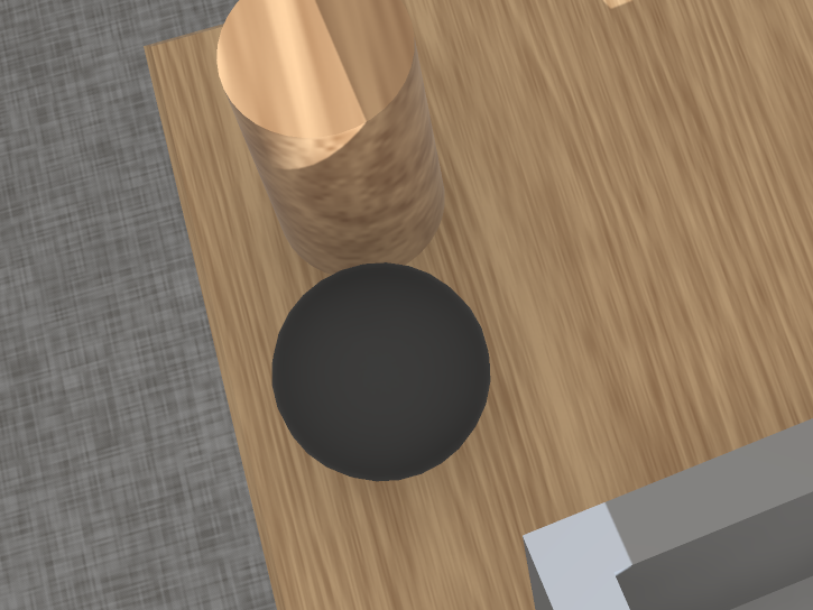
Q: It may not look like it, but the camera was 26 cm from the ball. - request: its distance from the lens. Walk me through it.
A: Depth ~ 26.0 cm (given)
No estimate is needed, so the answer is 26.0 cm.
